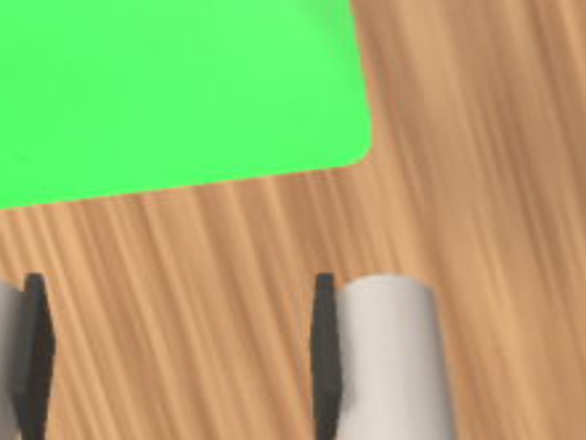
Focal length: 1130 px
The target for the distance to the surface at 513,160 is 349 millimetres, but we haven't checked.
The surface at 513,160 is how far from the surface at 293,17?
Approximately 69 millimetres.
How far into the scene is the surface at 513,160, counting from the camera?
Approximately 298 millimetres.
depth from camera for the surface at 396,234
Approximately 311 millimetres.
